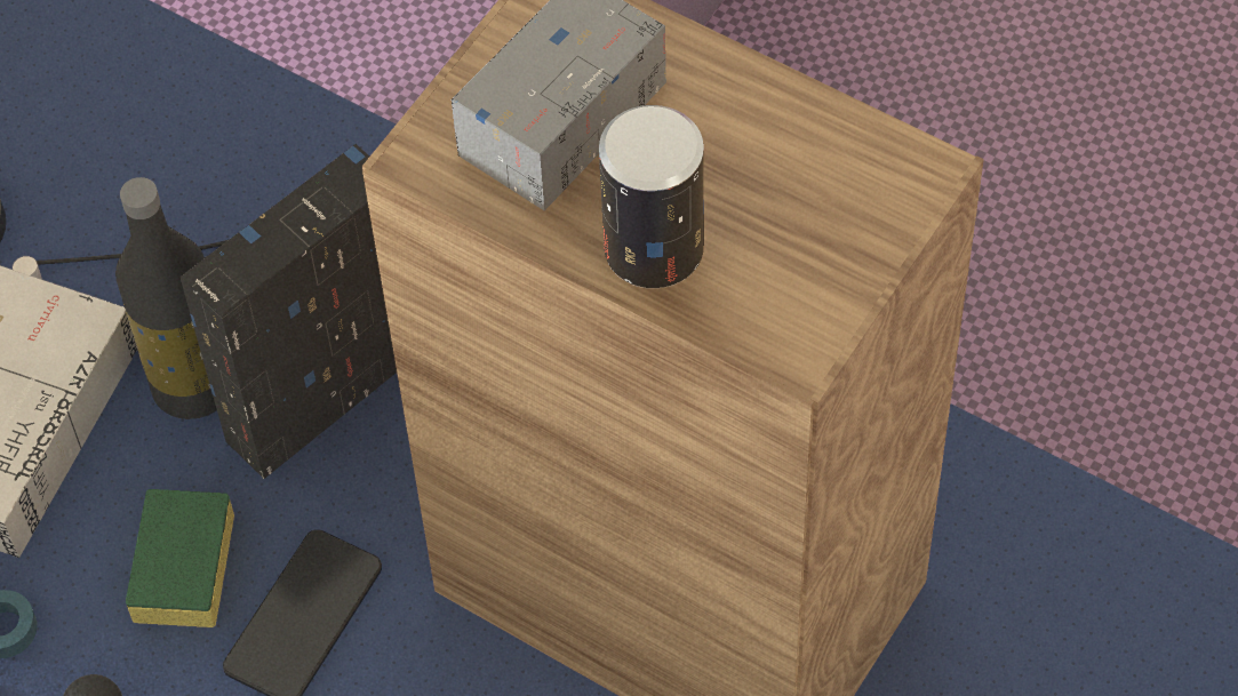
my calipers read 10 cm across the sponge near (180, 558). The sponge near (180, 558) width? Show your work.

Real size ≈ 10.0 cm (given)
Answer: 10.0 cm
